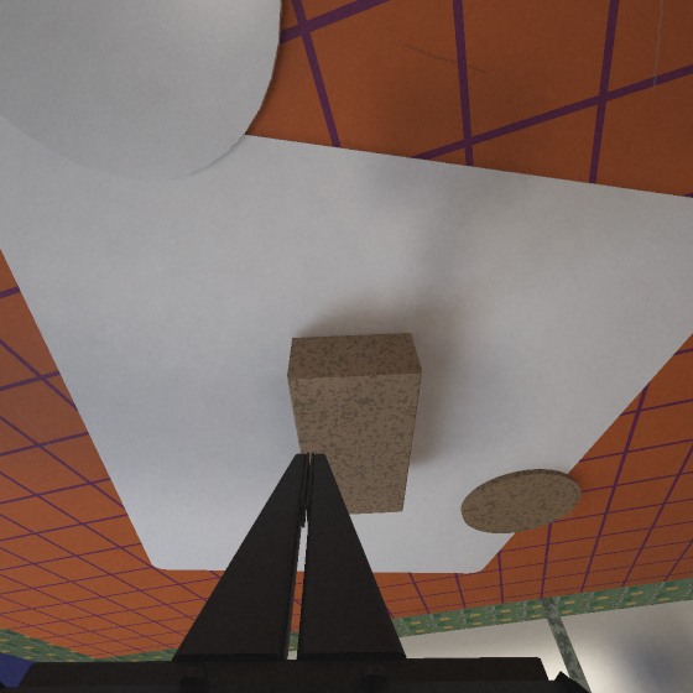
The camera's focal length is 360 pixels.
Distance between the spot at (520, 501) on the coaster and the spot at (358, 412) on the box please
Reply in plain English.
The distance is about 188 millimetres.

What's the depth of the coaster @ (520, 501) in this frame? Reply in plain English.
Estimated at 275 millimetres.

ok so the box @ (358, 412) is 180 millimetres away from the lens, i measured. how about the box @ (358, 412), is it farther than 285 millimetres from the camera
No.

